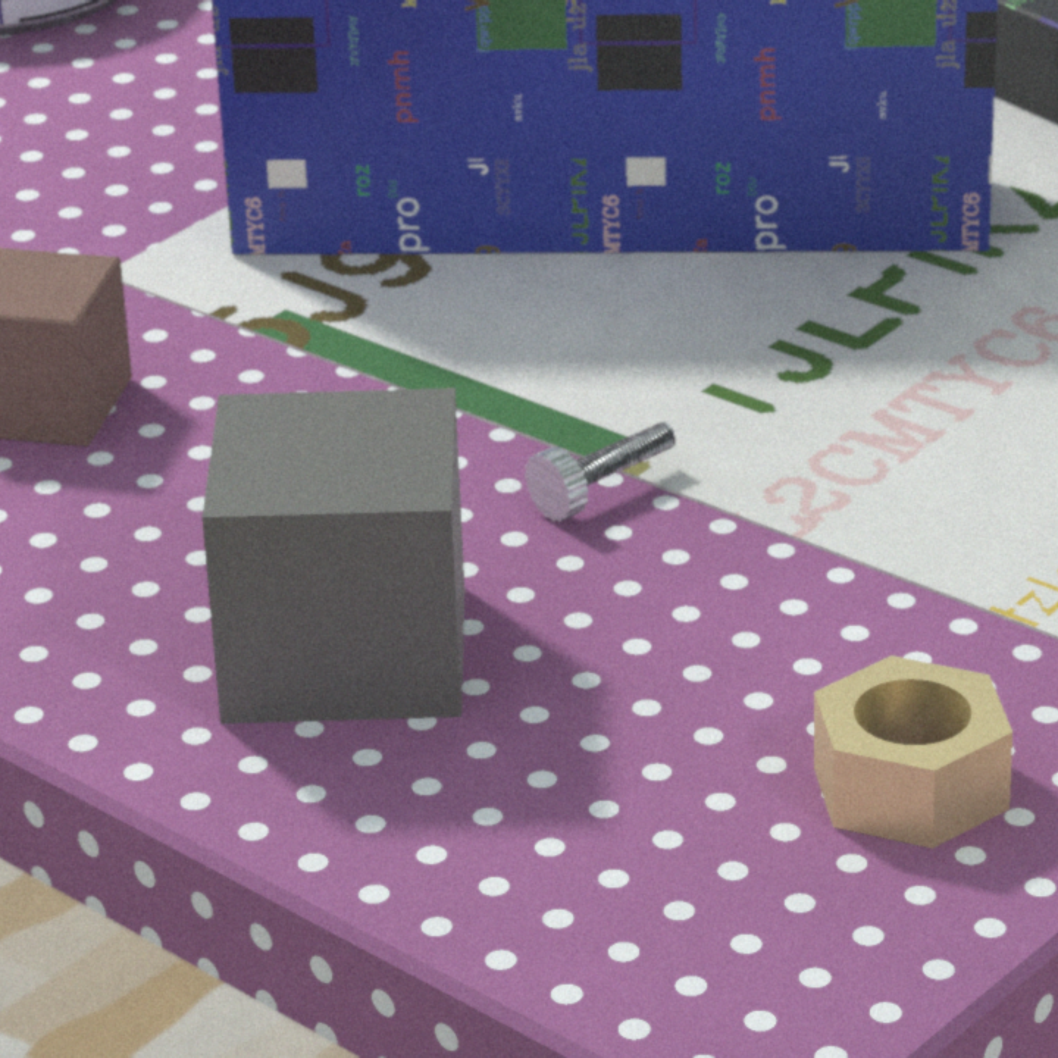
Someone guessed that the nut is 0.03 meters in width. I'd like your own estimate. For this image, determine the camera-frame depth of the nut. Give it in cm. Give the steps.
Physical span: about 3.5 cm
Opposite edges: (814, 751), (1011, 751)
Span in the image = 1011 - 814 = 197 px
Focal length: about 3890 px
Depth = focal length * physical span / span in the image = 3890 * 3.5 / 197 = 69.1 cm
